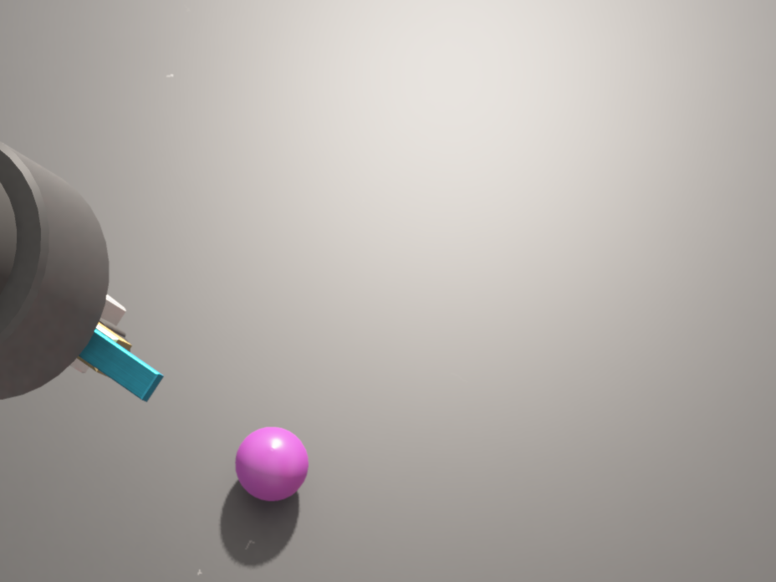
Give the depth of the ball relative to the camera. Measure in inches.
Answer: 41.8 inches
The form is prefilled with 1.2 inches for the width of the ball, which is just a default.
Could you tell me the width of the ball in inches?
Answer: 1.1 inches
